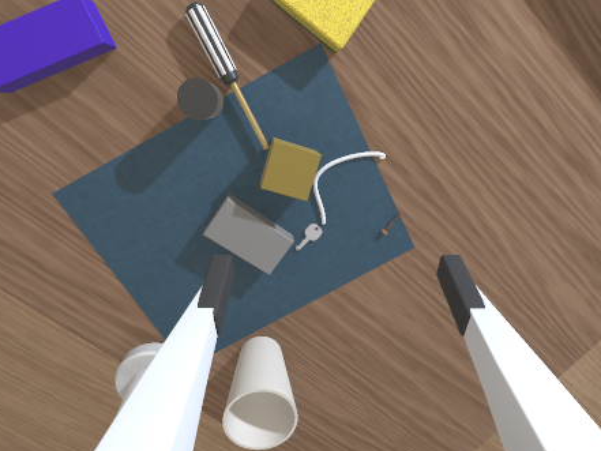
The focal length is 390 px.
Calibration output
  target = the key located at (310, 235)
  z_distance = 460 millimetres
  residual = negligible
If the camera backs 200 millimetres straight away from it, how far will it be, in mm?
Going by the figure you gave, it's 660 millimetres.
